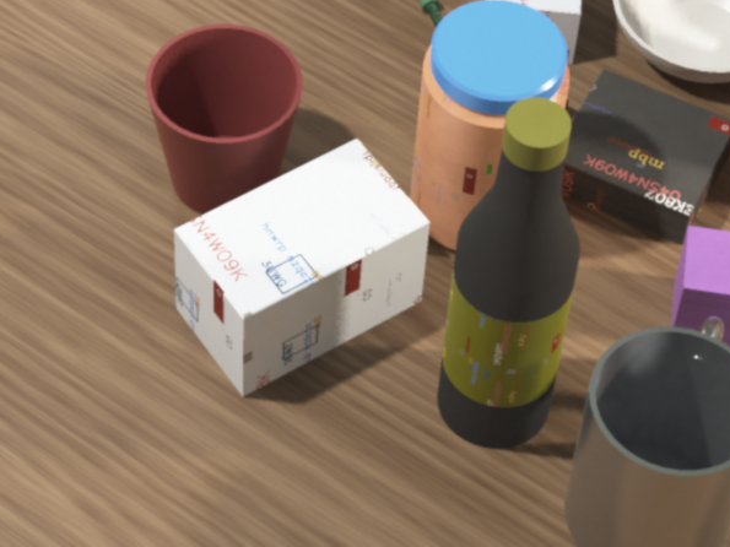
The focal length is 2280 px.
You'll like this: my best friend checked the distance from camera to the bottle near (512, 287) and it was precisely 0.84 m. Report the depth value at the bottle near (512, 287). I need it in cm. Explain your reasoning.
Depth = 84.0 cm, as given
No estimate is needed, so the answer is 84.0 cm.
